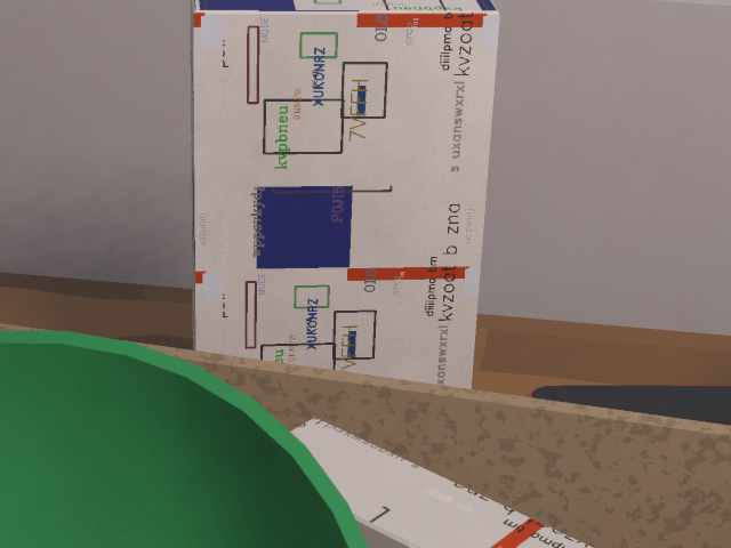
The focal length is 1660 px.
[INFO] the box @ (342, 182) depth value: 47.3 cm
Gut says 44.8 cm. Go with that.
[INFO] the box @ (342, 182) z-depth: 47.3 cm
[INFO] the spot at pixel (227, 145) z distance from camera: 46.4 cm
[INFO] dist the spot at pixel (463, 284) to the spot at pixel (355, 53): 8 cm
